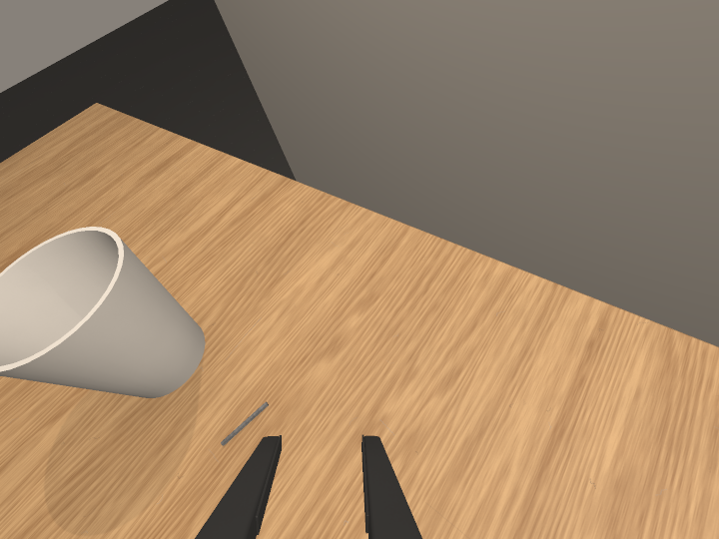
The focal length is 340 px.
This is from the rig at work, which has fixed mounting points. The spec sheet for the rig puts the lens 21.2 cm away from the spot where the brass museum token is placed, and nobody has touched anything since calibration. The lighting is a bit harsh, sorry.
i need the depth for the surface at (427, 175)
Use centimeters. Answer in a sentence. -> The distance from the camera to the surface at (427, 175) is 69.2 cm.
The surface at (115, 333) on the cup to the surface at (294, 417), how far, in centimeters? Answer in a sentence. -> The vector from the surface at (115, 333) on the cup to the surface at (294, 417) has a length of 11.3 cm.
